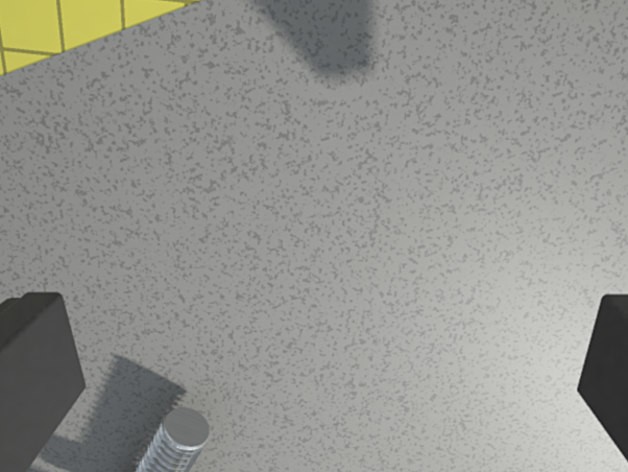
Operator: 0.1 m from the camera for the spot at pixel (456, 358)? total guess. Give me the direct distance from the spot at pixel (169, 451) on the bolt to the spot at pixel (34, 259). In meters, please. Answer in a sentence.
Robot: The distance from the spot at pixel (169, 451) on the bolt to the spot at pixel (34, 259) is 0.07 m.
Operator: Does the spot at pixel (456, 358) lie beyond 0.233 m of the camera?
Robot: No.
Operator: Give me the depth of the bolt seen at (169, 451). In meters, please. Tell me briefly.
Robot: The bolt seen at (169, 451) sits 0.14 m from the camera.
